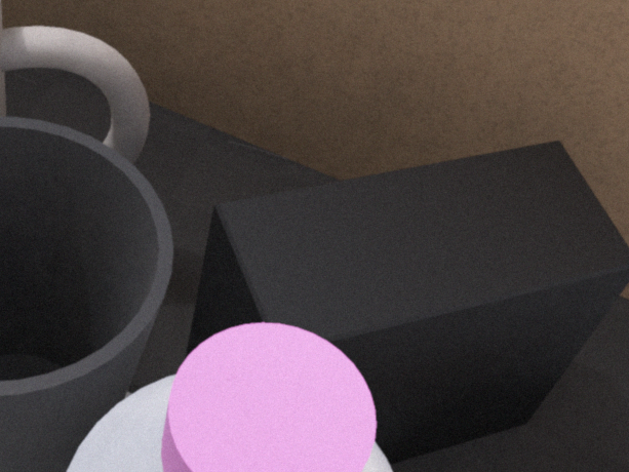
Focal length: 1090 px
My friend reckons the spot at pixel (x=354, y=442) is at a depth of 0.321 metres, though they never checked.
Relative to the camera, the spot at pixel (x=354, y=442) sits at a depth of 0.156 metres.
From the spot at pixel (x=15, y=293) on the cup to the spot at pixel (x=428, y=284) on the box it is 0.108 metres.
